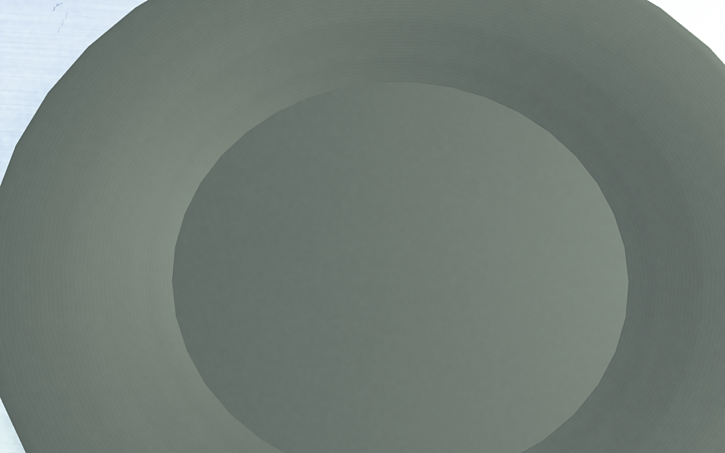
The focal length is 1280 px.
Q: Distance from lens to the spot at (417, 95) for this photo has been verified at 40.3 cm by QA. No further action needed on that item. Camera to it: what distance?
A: 40.3 cm.
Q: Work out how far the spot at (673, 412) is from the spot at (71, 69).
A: ~20.1 cm.
